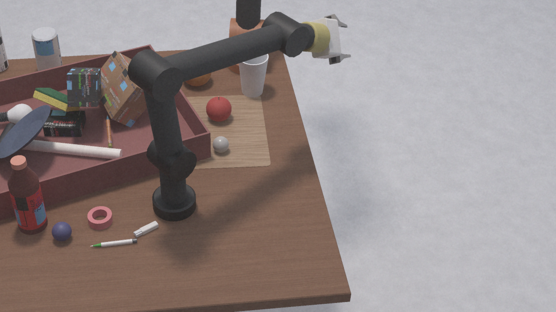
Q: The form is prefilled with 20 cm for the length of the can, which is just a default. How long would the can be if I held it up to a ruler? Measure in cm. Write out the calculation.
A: Depth ≈ 199.1 cm
Edge pixels: (42, 27), (50, 67)
Size in pixels = √((50 - 42)² + (67 - 27)²) = 41 px
Focal length ≈ 760 px
Actual size = depth · size in pixels / focal length = 199.1 · 41 / 760 = 10.7 cm
